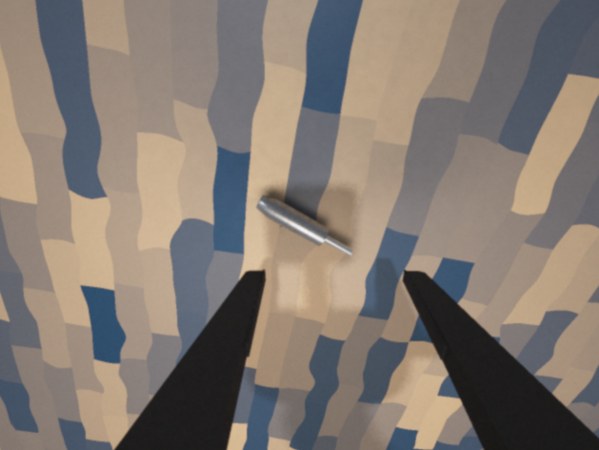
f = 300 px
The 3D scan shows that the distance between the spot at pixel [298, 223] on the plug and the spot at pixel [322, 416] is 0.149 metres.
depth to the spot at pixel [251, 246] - 0.149 metres
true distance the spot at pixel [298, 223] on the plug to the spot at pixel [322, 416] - 0.149 metres
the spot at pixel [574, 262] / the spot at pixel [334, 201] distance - 0.125 metres
